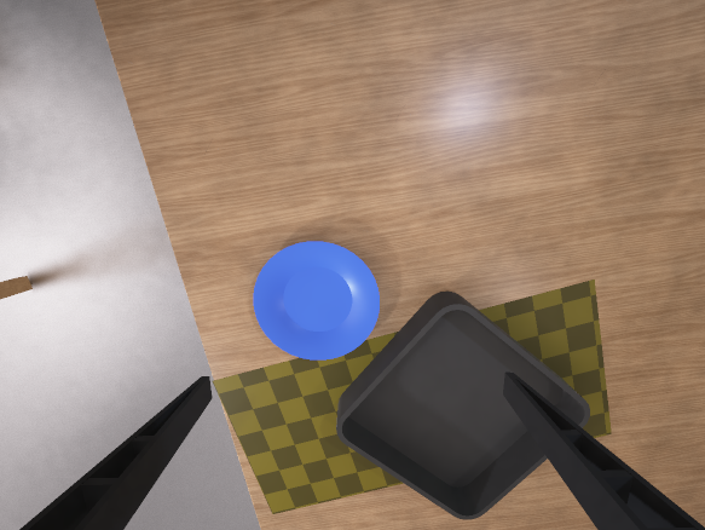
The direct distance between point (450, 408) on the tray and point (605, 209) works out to 0.313 metres.
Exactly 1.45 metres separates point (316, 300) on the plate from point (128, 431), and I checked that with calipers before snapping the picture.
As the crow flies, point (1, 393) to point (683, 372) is 2.086 metres.
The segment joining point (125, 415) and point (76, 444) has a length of 0.268 metres.
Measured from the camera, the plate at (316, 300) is 0.383 metres away.
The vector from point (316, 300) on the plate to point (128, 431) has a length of 1.45 metres.
